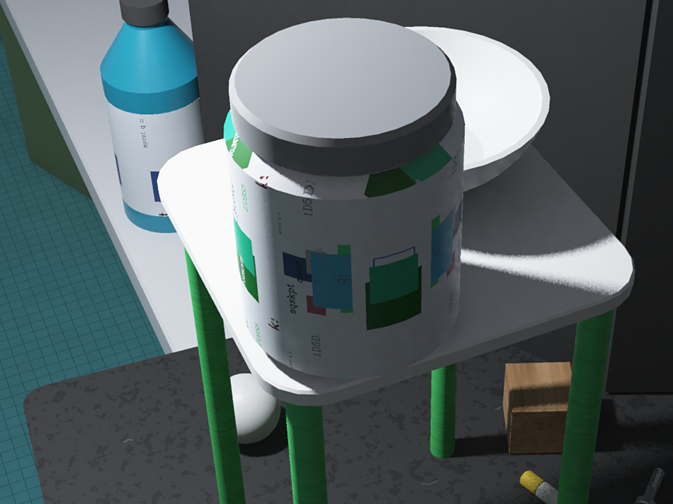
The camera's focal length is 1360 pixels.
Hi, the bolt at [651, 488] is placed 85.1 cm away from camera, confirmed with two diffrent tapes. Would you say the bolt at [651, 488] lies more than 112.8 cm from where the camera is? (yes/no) no
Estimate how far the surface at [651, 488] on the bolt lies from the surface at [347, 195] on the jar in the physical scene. roughly 44.1 cm
